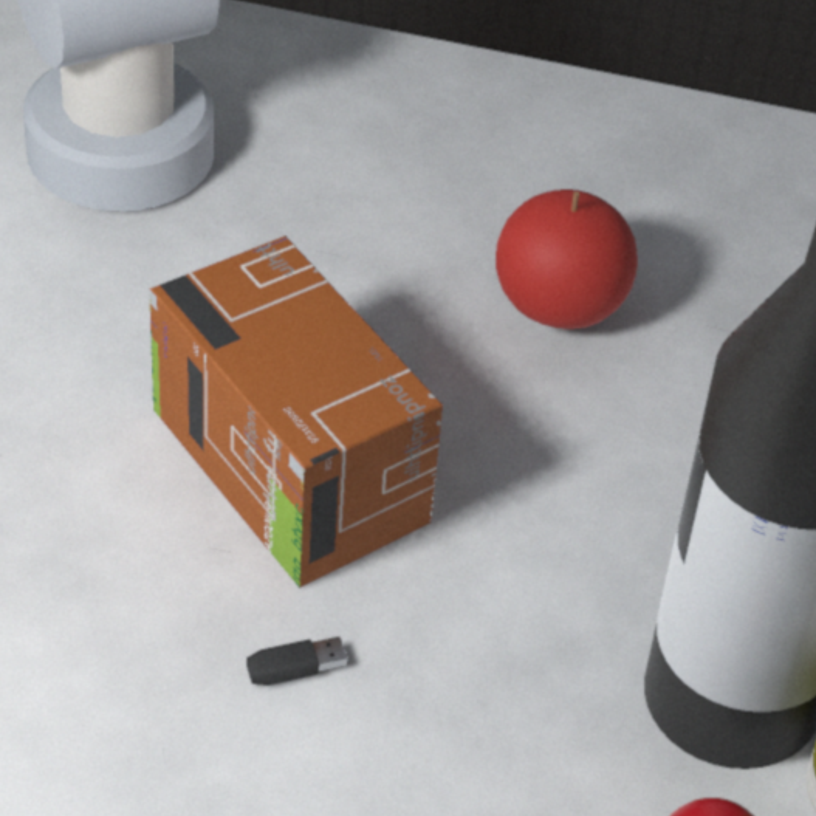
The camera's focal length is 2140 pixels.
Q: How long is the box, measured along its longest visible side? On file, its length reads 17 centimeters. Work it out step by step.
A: Real span = 17.0 cm (your figure)
No estimate is needed, so the answer is 17.0 cm.
